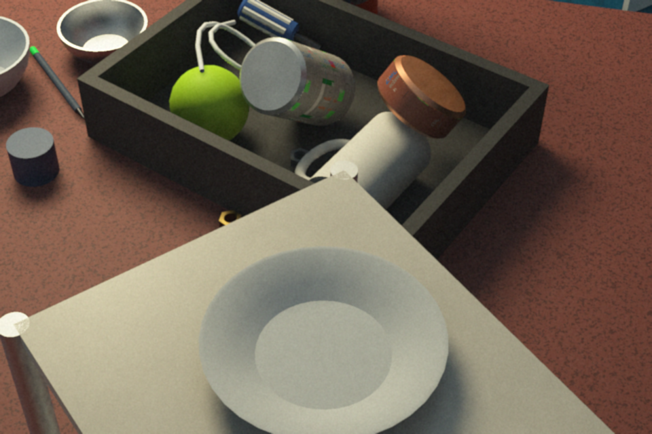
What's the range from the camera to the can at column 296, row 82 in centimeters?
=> 106.2
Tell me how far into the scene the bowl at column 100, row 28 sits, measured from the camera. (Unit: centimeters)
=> 128
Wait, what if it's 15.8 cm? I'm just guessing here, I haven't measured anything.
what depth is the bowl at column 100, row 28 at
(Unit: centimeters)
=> 128
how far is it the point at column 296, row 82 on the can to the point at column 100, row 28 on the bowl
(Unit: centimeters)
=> 32.6
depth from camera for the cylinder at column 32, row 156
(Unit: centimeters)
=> 108.5
